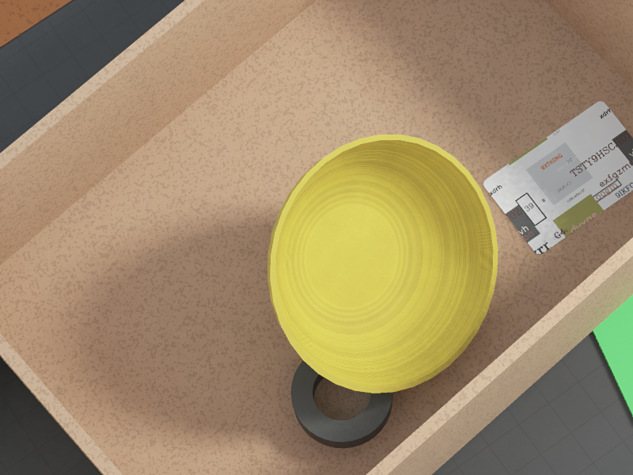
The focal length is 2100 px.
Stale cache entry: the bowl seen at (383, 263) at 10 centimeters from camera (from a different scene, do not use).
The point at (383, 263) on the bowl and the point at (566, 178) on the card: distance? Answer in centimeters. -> 12 centimeters
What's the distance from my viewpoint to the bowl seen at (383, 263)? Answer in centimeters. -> 116.9 centimeters
